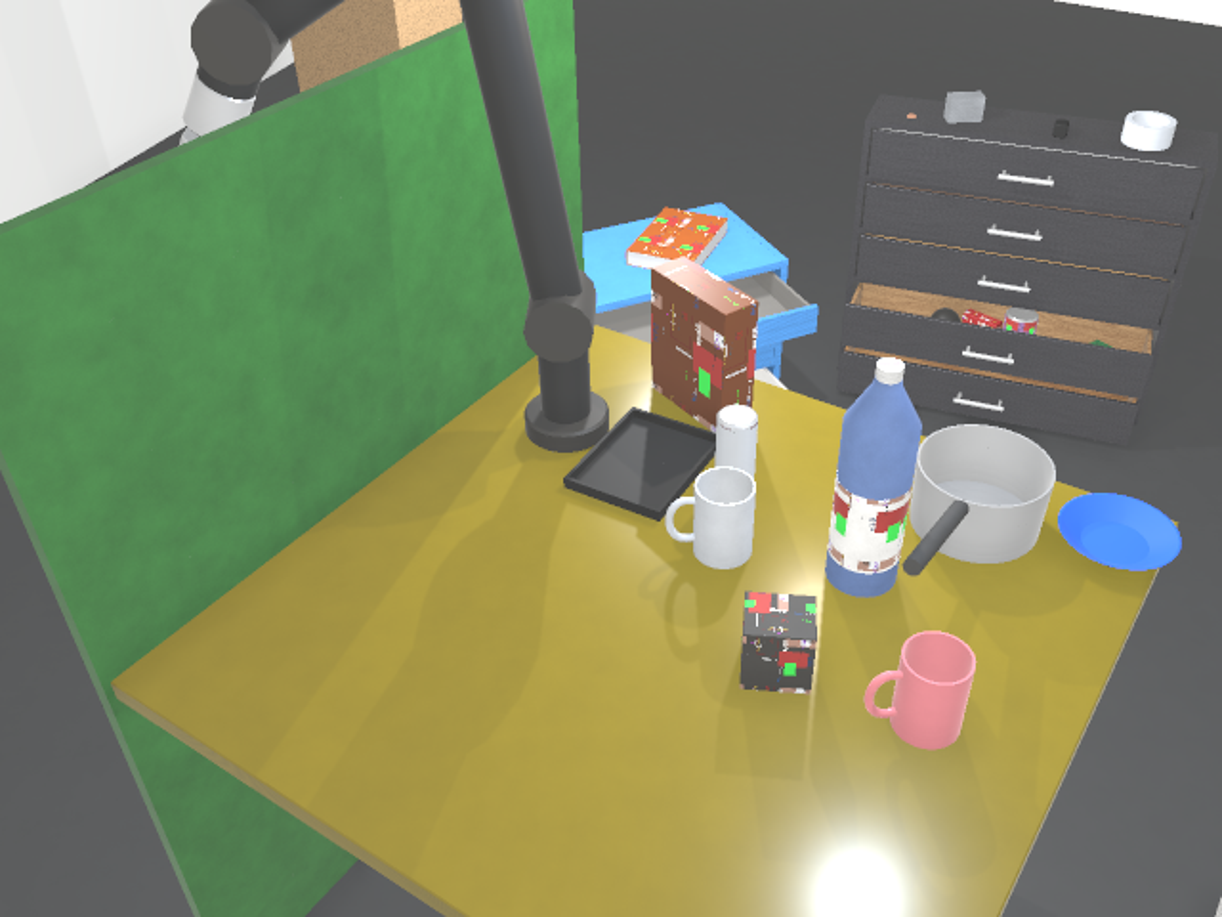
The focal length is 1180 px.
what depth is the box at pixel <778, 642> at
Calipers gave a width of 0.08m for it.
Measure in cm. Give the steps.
Physical size = 8.0 cm (your figure)
Edge pixels: (743, 640), (816, 645)
Size in the image = sqrt((816 - 743)^2 + (645 - 640)^2) = 73 px
Distance = focal length * physical size / size in the image = 1180 * 8.0 / 73 = 129.3 cm
